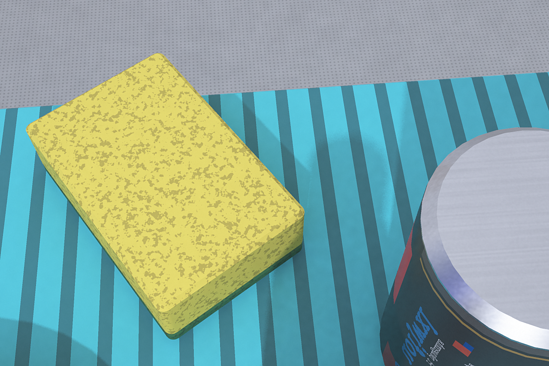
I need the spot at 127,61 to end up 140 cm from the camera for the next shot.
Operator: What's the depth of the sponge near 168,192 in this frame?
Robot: 30.6 cm
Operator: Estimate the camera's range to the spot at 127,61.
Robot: 152.4 cm
